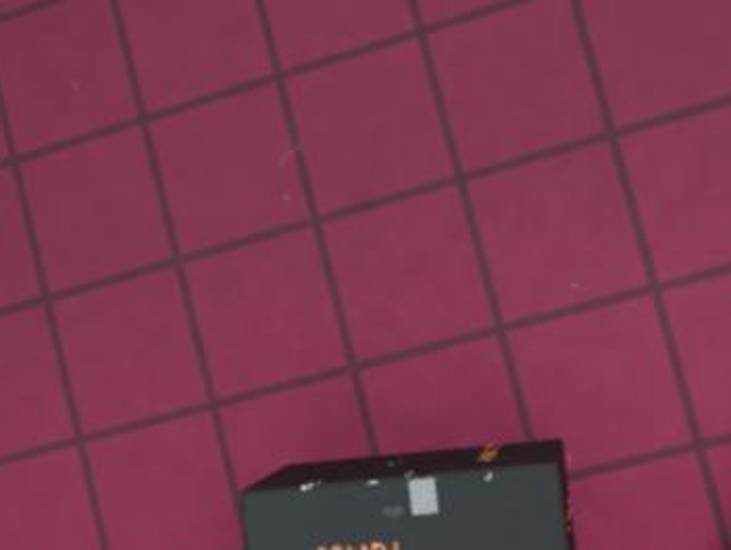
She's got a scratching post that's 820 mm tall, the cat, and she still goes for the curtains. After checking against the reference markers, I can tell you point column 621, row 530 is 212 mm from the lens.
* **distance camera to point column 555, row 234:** 218 mm.
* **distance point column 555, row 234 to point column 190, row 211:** 101 mm.
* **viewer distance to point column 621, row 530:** 212 mm.
